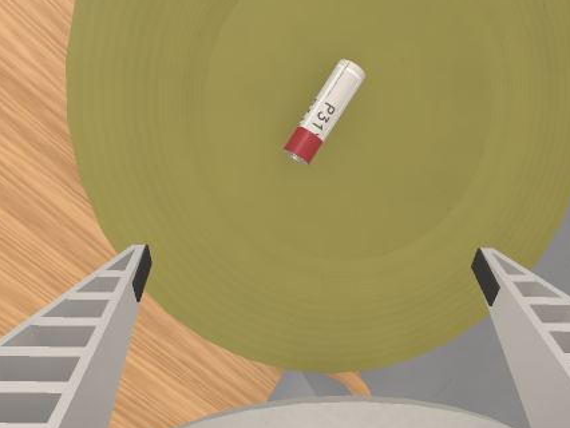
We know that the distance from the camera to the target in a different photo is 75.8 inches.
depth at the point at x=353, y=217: 9.2 inches
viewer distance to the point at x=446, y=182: 9.6 inches
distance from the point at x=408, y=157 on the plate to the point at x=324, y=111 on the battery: 2.3 inches
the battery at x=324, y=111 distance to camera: 8.1 inches
